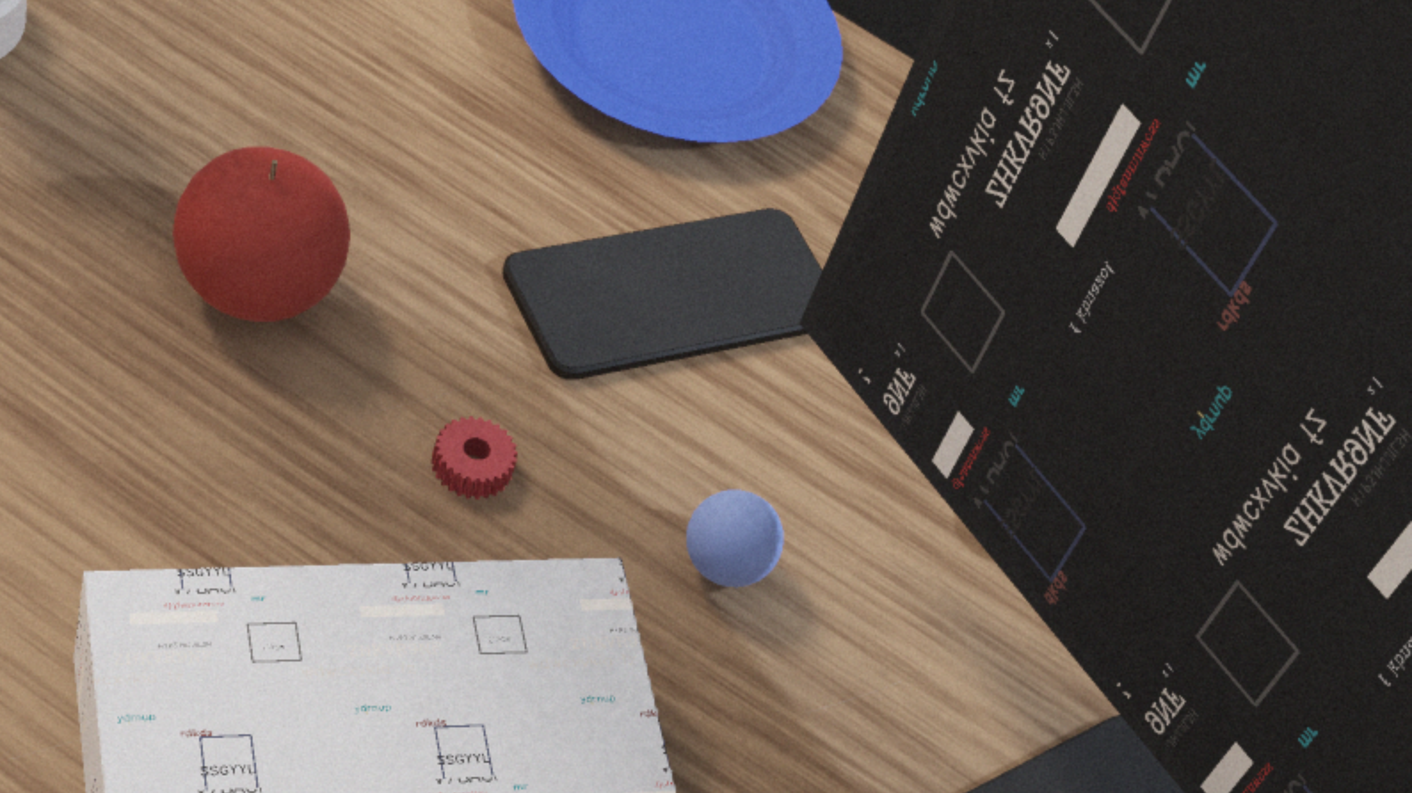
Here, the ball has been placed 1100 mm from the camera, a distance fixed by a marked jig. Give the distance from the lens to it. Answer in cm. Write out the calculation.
Distance ≈ 110.0 cm, as given
Answer: 110.0 cm
